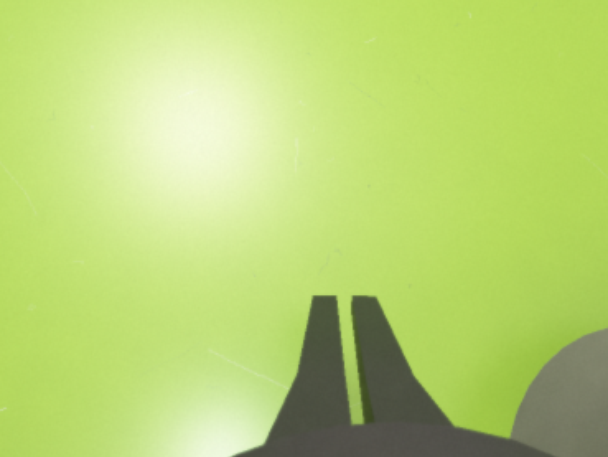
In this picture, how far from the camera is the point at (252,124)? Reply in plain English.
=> The depth is 187 mm.
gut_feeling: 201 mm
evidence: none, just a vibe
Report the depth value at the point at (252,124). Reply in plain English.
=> Around 187 mm.
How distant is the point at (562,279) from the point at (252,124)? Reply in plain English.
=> Somewhere around 126 mm.
